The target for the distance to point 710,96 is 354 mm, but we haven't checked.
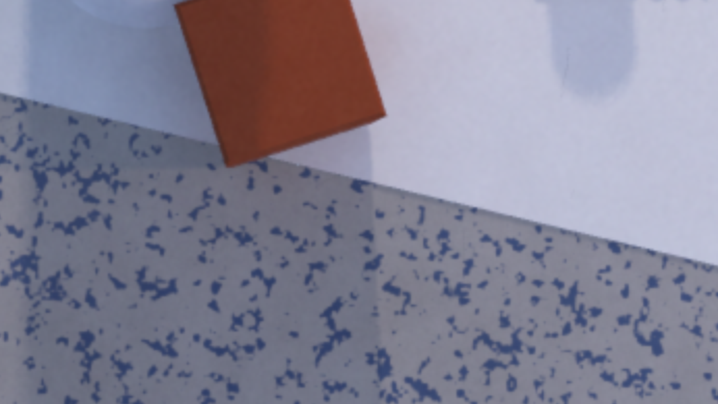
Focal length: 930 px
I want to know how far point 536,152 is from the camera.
284 mm.
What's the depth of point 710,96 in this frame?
288 mm.
